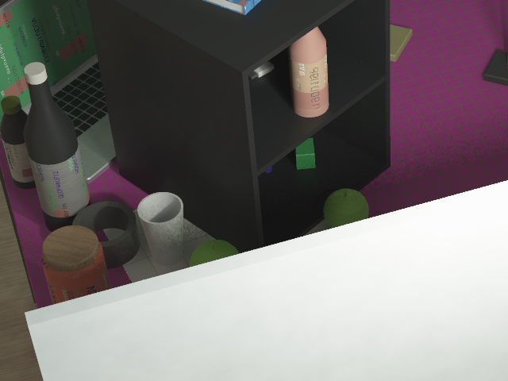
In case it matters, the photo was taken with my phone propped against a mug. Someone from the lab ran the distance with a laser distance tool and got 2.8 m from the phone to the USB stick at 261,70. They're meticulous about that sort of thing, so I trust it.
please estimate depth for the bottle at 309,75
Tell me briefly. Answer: 2.63 m from the camera.
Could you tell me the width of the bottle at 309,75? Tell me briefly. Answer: 0.07 m
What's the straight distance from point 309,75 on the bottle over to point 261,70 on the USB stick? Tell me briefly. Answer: Straight line: 0.2 m.
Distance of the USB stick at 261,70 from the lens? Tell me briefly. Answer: Using the given value, 2.8 m.
